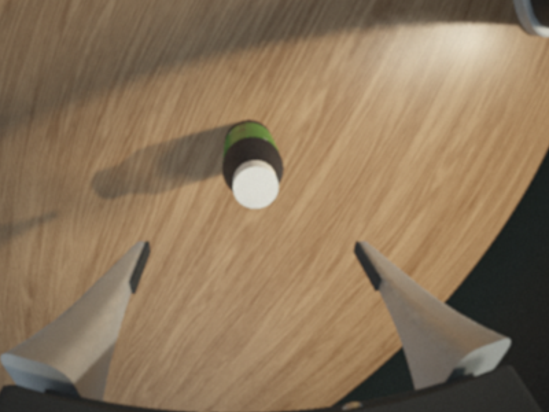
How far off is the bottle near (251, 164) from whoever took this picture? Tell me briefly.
Estimated at 21 cm.
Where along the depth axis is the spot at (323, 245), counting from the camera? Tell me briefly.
Around 38 cm.
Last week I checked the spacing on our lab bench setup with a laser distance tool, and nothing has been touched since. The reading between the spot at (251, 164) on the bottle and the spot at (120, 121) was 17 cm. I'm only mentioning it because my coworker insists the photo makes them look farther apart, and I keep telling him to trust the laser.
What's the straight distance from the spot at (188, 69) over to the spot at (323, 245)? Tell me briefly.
It comes to 25 cm.
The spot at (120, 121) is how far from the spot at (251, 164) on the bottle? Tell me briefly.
Straight line: 17 cm.
